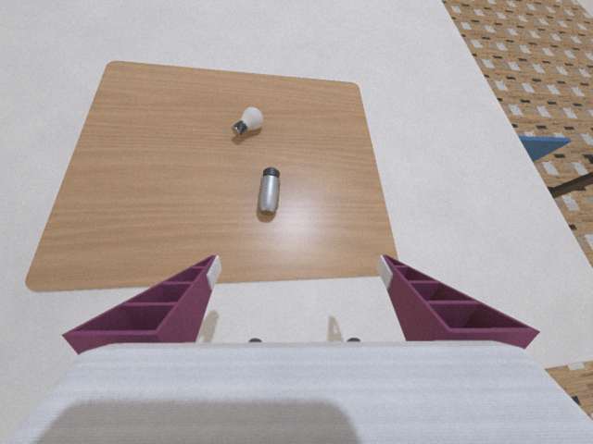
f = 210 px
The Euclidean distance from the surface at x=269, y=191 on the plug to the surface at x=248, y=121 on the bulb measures 3.9 in.
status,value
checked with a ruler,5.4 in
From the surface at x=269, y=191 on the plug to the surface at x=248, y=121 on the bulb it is 5.4 in.
